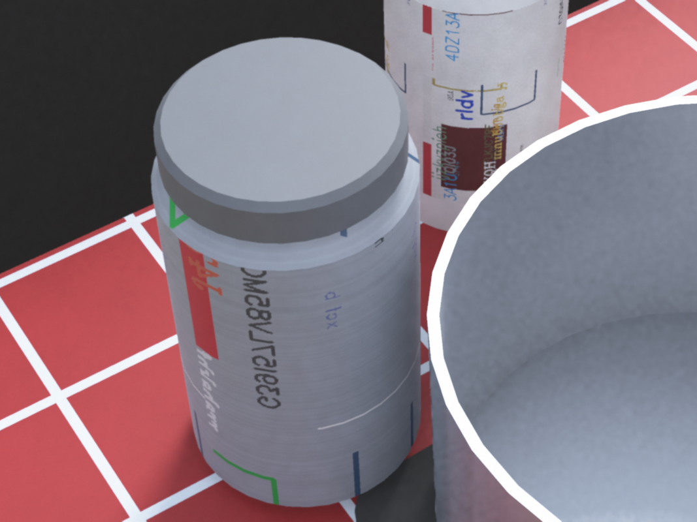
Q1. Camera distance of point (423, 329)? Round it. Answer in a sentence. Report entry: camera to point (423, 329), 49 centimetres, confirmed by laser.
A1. Relative to the camera, point (423, 329) sits at a depth of 49 centimetres.

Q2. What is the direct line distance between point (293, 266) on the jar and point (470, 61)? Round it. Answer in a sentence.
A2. Taking depth into account, point (293, 266) on the jar and point (470, 61) are 12 centimetres apart.

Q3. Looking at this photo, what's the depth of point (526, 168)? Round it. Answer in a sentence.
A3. The distance from the camera to point (526, 168) is 42 centimetres.

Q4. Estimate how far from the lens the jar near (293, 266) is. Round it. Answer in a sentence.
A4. The distance from the camera to the jar near (293, 266) is 37 centimetres.

